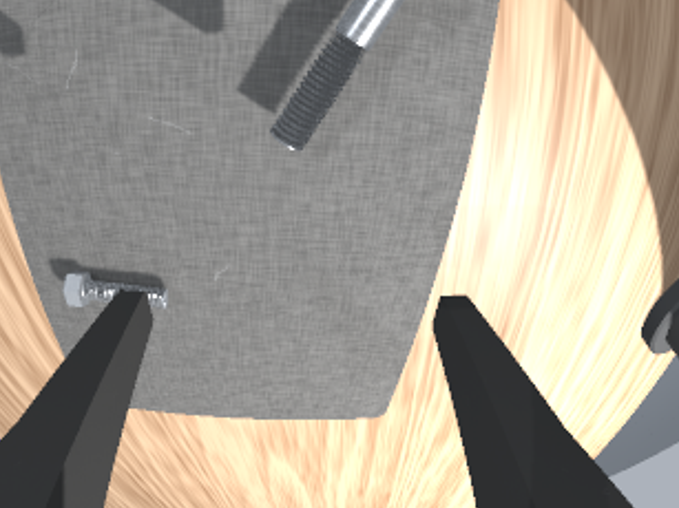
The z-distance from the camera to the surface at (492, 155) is 201 millimeters.
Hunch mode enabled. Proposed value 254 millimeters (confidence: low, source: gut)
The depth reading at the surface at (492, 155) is 201 millimeters.
